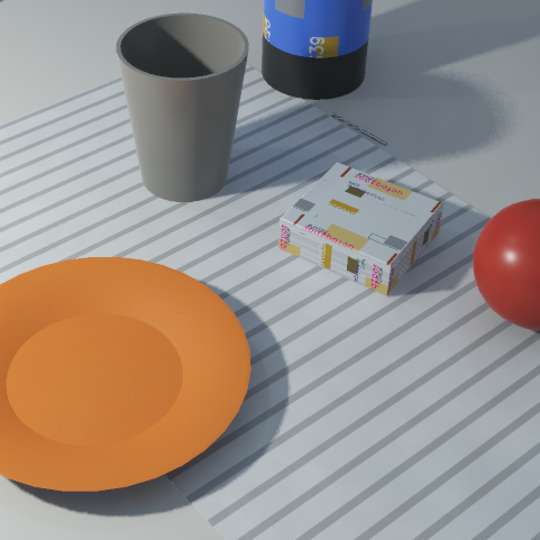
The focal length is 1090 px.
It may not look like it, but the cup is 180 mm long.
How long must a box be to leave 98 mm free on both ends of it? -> 376 mm
